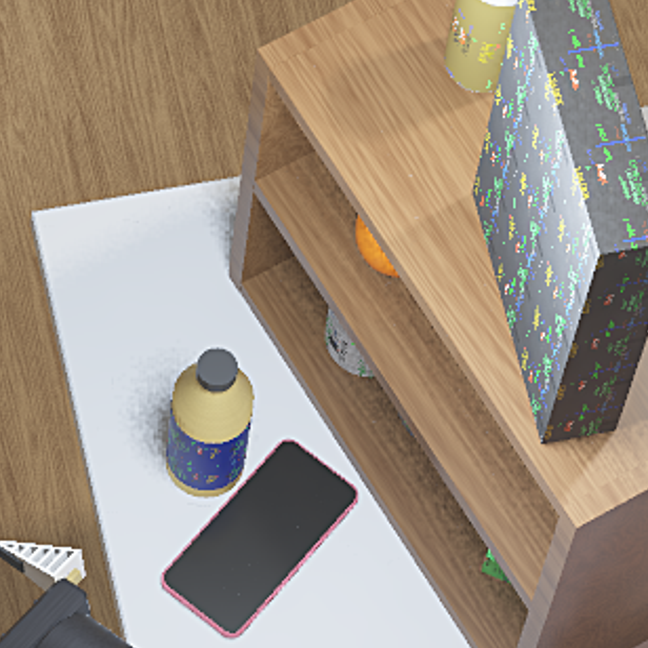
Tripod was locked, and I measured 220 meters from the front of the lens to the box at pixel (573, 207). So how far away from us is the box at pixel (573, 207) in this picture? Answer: Roughly 2.75 meters. The 220 meters figure must have the wrong number or unit.
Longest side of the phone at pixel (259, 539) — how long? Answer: About 0.16 meters.
